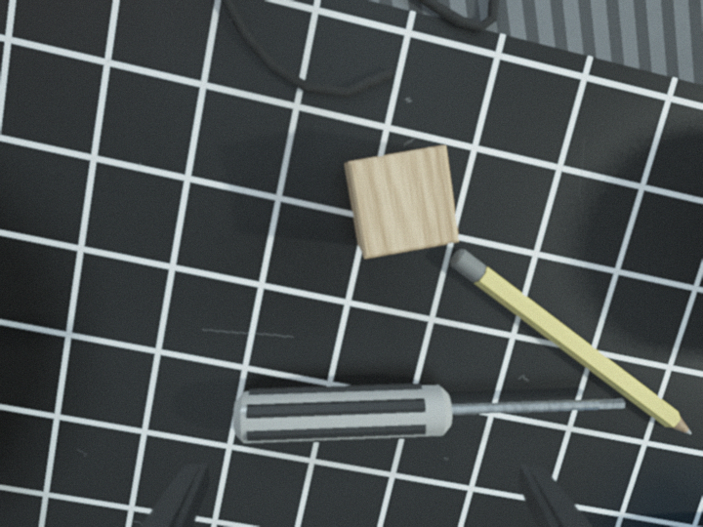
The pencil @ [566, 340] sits 0.2m from the camera.
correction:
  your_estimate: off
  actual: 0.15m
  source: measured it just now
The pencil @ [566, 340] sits 0.15m from the camera.
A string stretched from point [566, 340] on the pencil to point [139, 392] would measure 0.12m.
